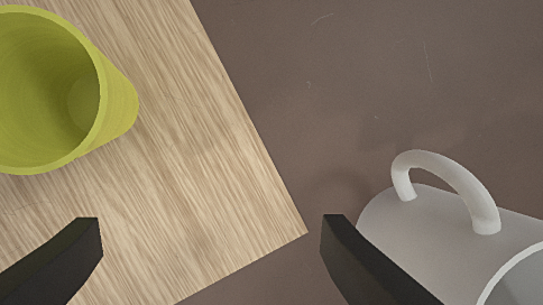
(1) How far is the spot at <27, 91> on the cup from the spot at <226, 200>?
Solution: ~5.3 in
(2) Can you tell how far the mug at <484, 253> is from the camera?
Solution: About 5.2 in.
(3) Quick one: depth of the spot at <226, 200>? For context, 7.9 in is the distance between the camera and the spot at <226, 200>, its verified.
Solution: That's 7.9 in.
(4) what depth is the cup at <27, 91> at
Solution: The depth is 5.5 in.
